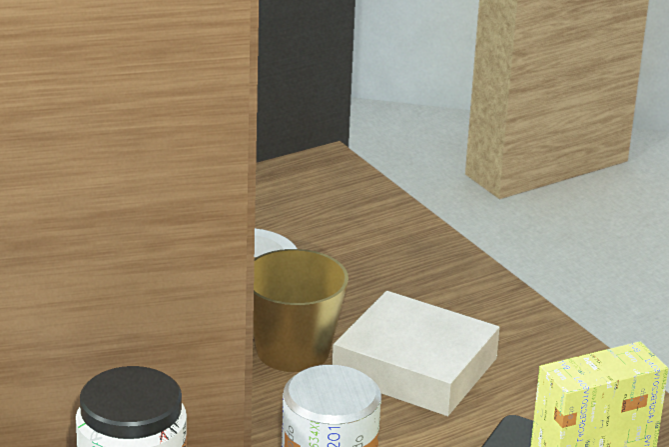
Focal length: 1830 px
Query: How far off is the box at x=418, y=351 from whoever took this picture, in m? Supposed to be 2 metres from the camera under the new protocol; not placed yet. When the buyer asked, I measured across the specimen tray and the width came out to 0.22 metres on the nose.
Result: Around 1.57 metres.
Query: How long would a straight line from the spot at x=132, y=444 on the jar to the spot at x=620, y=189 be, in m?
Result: Around 2.65 metres.
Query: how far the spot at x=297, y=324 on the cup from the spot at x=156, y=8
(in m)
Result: Around 0.4 metres.
